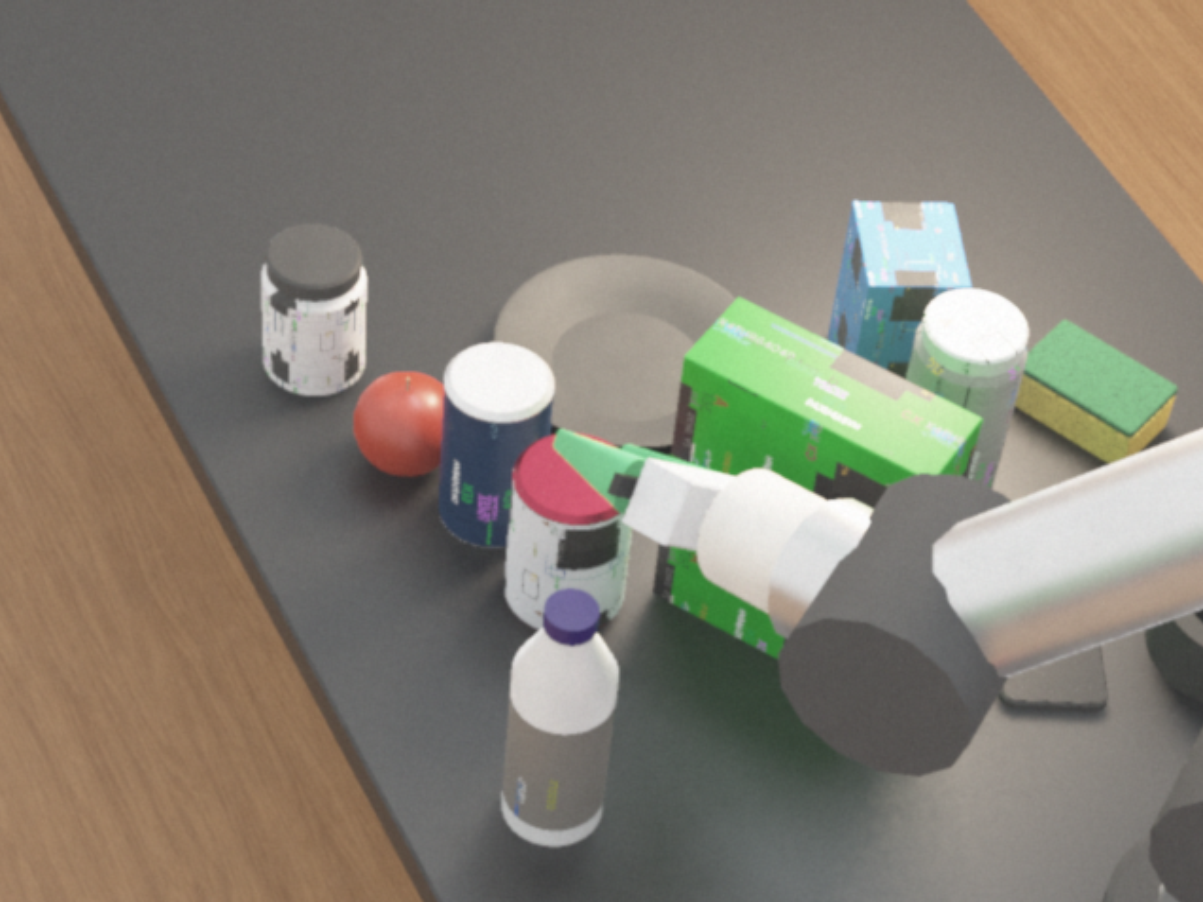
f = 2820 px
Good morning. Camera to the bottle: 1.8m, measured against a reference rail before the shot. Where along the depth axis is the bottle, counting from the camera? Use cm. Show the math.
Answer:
Distance: about 180.0 cm (your figure)
There's nothing to calculate: the depth is 180.0 cm.
